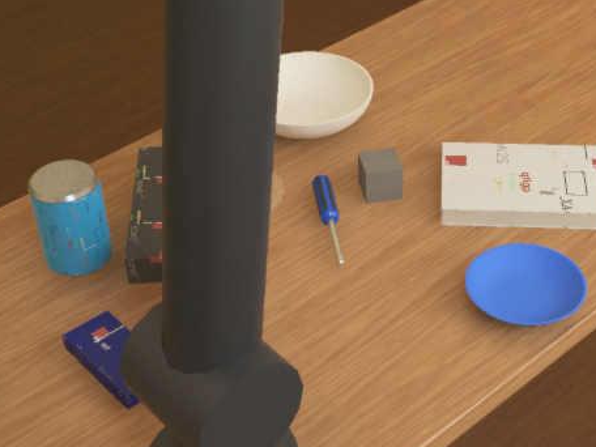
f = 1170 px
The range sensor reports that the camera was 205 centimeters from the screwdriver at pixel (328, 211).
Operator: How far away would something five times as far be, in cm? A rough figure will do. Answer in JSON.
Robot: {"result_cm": 1025}
